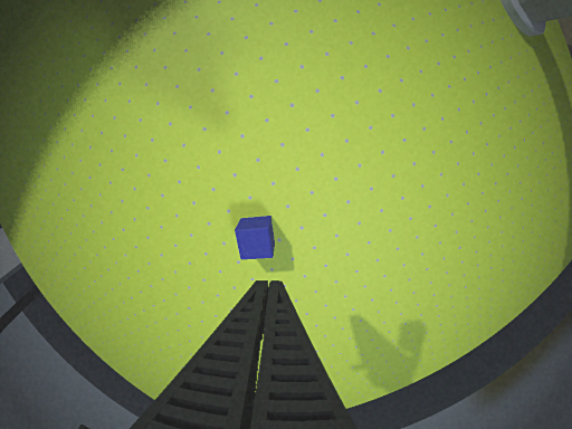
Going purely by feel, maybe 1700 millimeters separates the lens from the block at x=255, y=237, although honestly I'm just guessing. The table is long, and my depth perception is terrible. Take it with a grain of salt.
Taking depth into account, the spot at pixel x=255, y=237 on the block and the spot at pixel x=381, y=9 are 240 millimeters apart.
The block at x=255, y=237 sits 197 millimeters from the camera.
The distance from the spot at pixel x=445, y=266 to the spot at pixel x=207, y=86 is 321 millimeters.
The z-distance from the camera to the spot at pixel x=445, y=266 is 242 millimeters.
